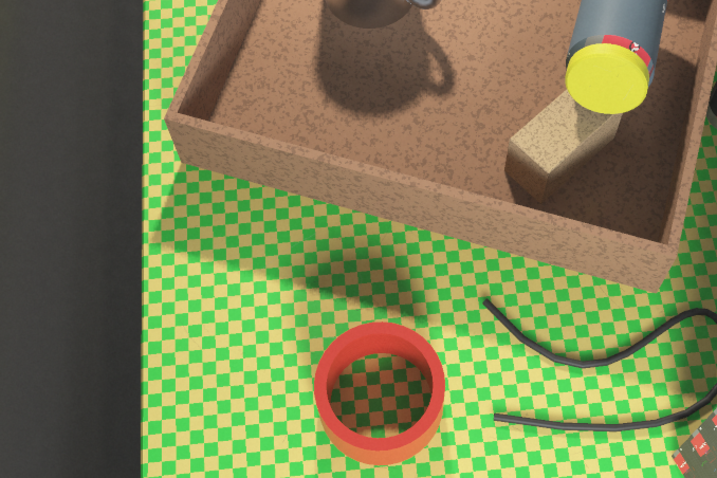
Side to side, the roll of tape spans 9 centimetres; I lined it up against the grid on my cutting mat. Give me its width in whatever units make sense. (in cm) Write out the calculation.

Physical size = 9.0 cm (as stated)
Answer: 9.0 cm
